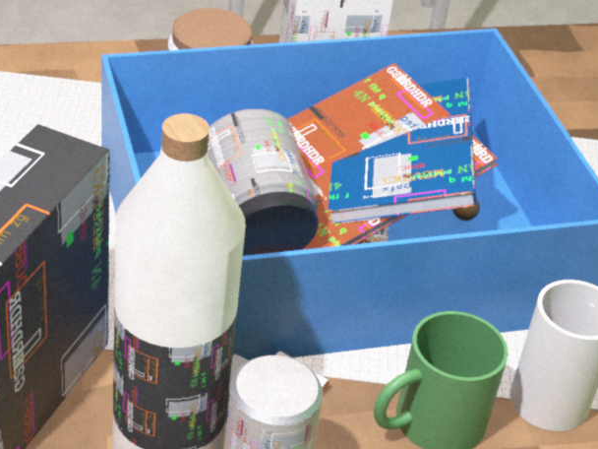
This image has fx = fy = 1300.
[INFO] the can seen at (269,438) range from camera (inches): 35.9
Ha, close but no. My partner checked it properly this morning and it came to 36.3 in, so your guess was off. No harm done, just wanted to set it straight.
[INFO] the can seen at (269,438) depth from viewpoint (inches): 36.3
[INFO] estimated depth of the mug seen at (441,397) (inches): 40.2
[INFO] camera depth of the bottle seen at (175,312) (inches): 34.8
